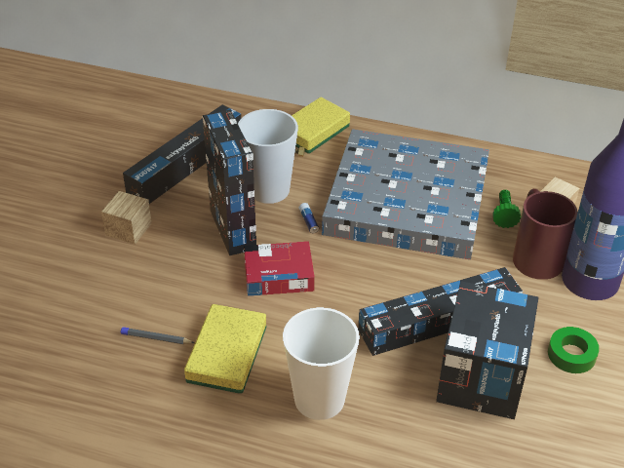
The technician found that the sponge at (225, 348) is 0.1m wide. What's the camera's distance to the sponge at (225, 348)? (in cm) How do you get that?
Real span = 10.0 cm (given)
Endpoints: (197, 337), (254, 358)
Span in pixels = sqrt((254 - 197)^2 + (358 - 337)^2) = 61 px
Focal length: about 1000 px
Distance from the camera = focal length * real span / span in pixels = 1000 * 10.0 / 61 = 163.9 cm
